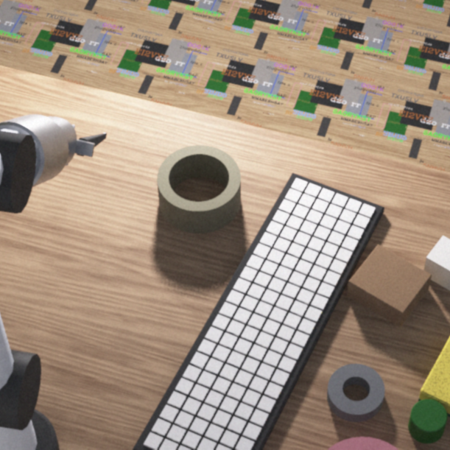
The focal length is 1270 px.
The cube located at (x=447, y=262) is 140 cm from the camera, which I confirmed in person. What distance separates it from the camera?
140 cm.
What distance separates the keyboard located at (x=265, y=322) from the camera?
137 cm.
